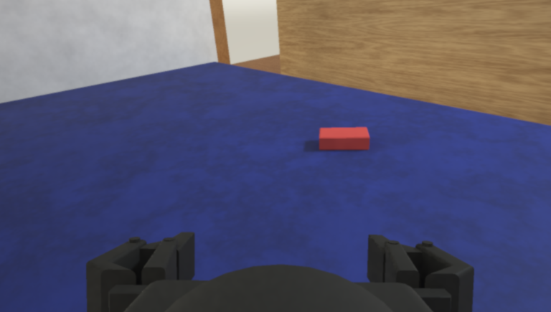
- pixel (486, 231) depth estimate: 10.4 inches
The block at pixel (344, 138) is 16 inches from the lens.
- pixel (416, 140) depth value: 16.7 inches
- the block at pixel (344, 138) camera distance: 16 inches
